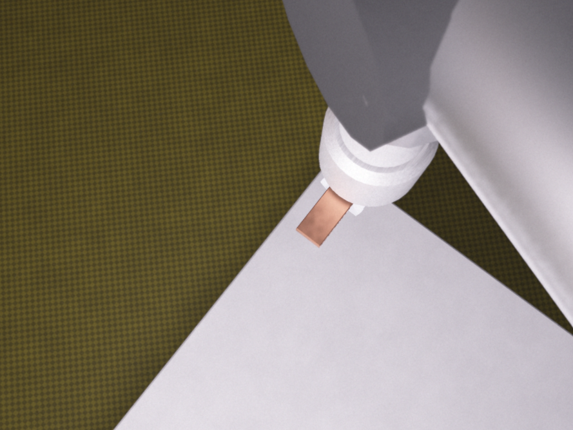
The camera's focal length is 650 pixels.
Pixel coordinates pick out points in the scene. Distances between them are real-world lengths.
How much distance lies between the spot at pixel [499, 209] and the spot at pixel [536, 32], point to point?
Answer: 4 centimetres
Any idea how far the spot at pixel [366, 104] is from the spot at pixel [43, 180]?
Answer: 156.9 centimetres
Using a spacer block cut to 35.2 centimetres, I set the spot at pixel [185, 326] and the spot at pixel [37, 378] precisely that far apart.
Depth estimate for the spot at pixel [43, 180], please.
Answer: 161.8 centimetres
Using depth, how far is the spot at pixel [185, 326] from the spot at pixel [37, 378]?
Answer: 35.2 centimetres
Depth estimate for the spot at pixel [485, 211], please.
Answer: 159.1 centimetres
